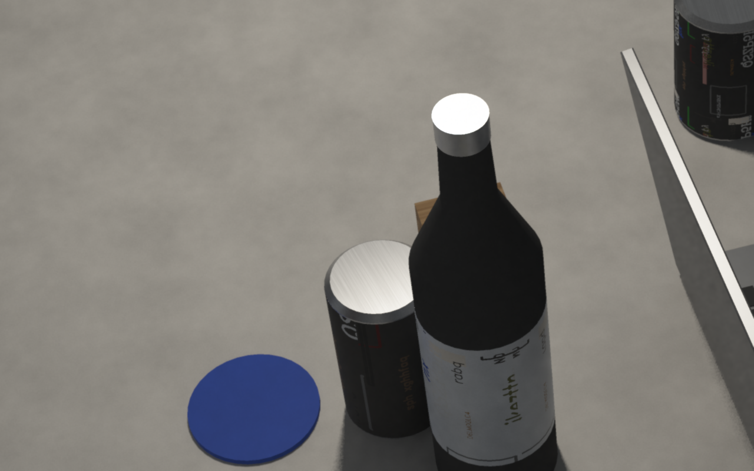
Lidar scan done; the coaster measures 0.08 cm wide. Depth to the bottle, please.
1.27 m
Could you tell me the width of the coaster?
It looks closer to 0.08 m, so I'd double-check that 0.08 cm.
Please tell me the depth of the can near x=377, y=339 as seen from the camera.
1.37 m
